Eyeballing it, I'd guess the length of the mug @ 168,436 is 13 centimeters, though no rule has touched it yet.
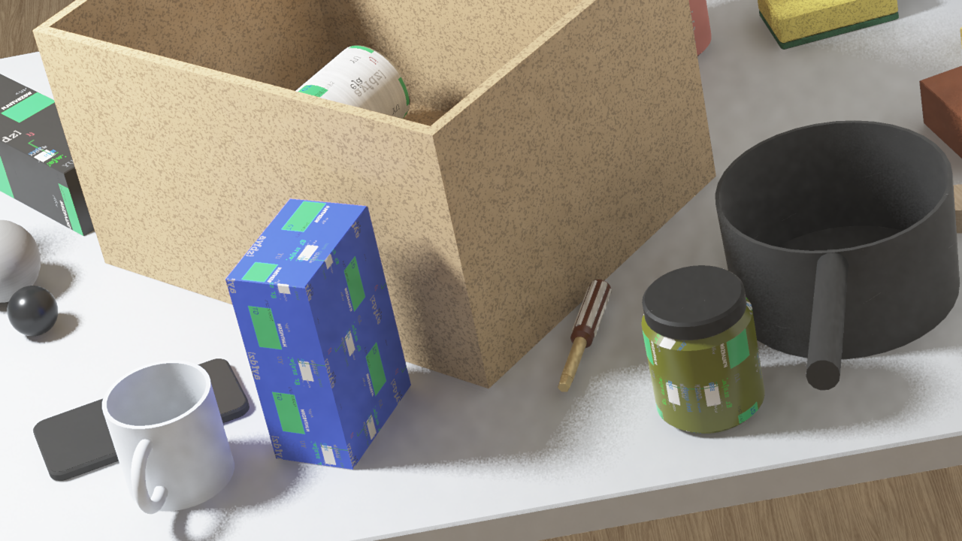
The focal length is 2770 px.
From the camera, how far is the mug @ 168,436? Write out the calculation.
True span ≈ 10.9 cm
Edges: (146, 364), (192, 507)
Apparent span = sqrt((192 - 146)^2 + (507 - 364)^2) = 150 px
Distance from the camera = focal length * true span / apparent span = 2770 * 10.9 / 150 = 201.3 cm
